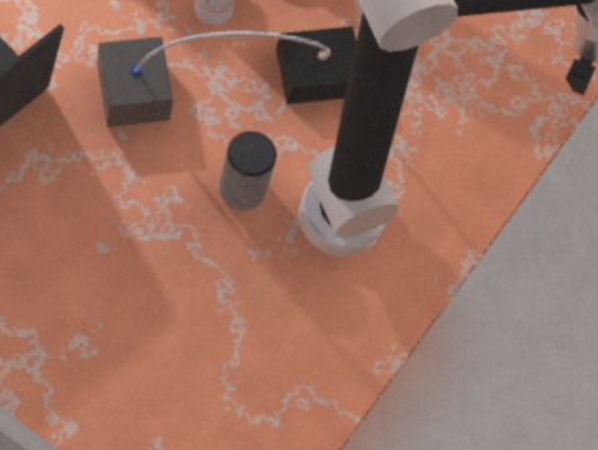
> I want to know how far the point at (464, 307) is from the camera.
3.49 m
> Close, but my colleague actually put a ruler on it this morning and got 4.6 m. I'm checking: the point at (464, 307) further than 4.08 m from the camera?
Yes
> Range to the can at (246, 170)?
3.5 m
